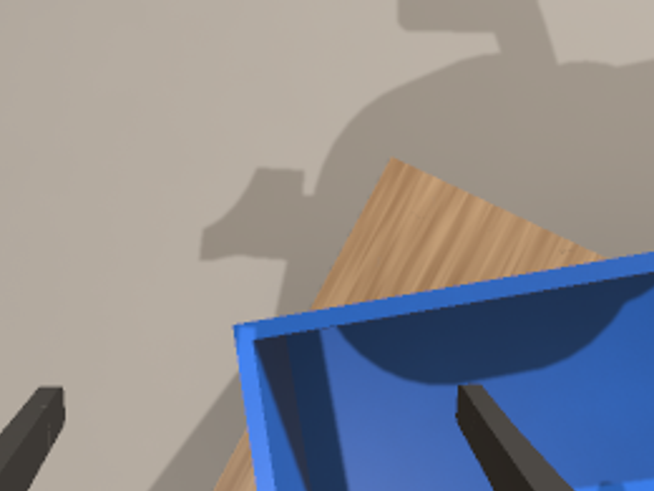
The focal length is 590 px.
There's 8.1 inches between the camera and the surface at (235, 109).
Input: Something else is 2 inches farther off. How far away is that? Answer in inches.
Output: 10.1 inches
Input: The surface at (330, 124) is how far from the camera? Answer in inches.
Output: roughly 8 inches
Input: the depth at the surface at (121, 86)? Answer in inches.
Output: roughly 8.3 inches
